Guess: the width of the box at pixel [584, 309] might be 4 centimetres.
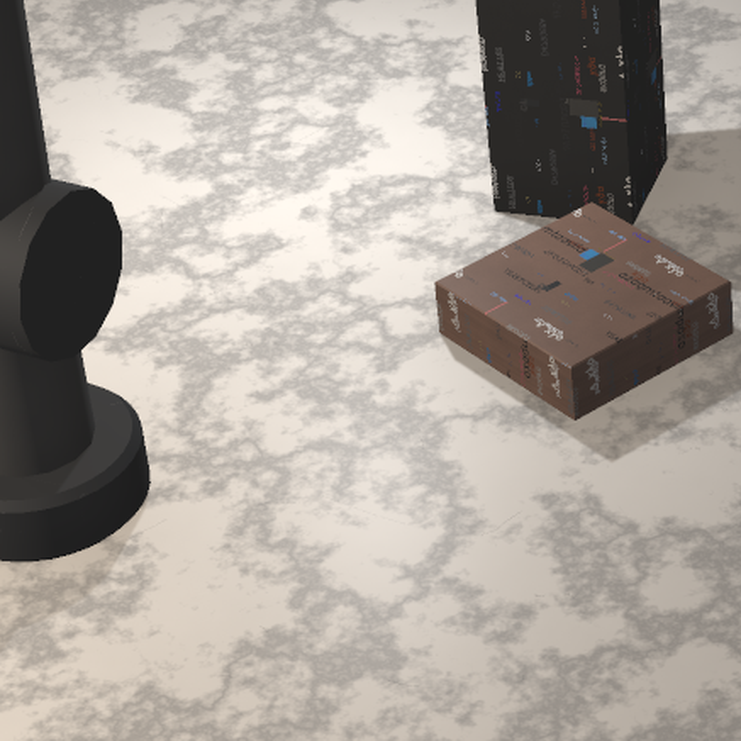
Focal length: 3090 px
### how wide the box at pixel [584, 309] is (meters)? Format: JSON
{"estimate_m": 0.11}

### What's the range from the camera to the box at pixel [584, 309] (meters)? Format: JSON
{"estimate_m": 1.47}

